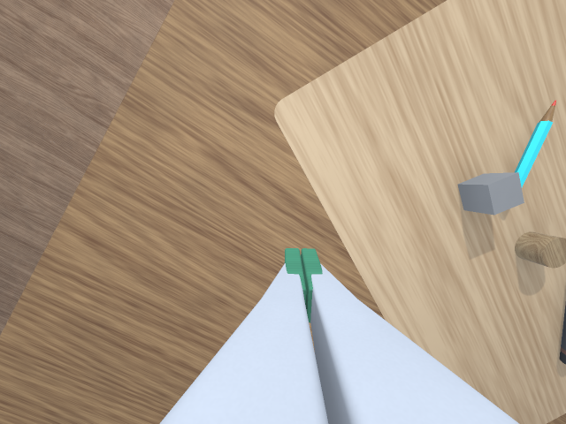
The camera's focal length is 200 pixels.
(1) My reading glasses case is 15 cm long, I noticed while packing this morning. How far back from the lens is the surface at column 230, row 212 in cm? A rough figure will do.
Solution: 19
